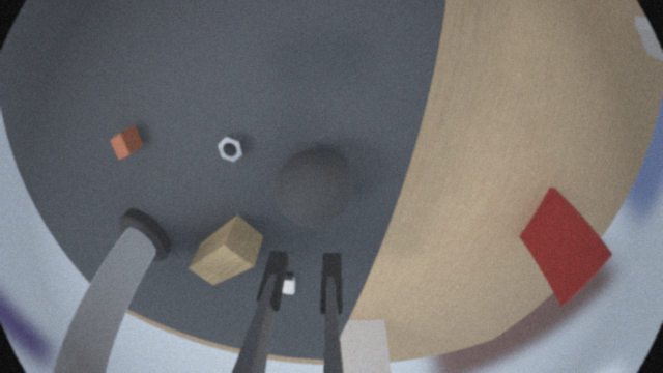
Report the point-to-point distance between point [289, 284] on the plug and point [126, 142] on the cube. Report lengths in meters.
0.254
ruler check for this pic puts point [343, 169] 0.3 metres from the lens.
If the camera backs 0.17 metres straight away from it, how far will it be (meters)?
0.47
